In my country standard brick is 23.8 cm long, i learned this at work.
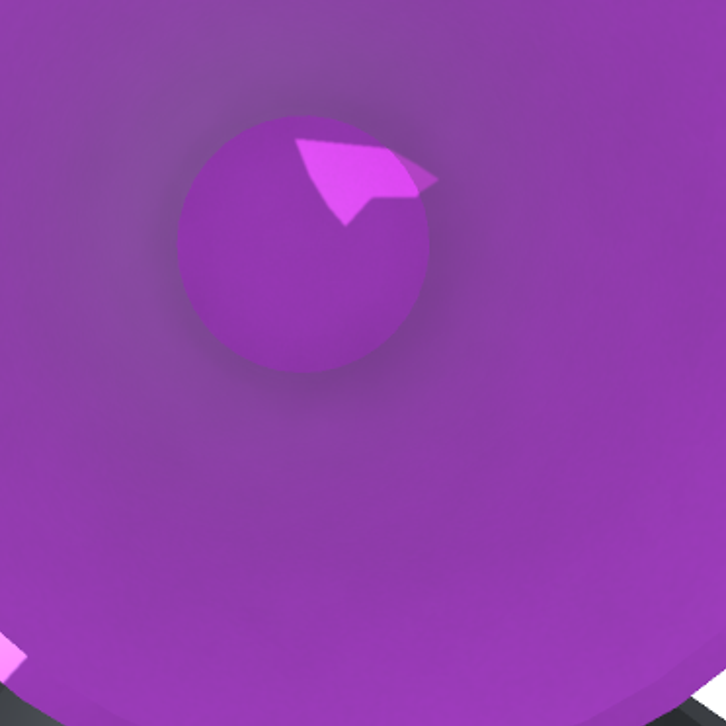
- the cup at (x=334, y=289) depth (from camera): 15.5 cm
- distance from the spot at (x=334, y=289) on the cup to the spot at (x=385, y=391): 2.8 cm
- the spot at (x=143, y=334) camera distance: 11.7 cm
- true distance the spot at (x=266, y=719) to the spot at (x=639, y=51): 6.8 cm
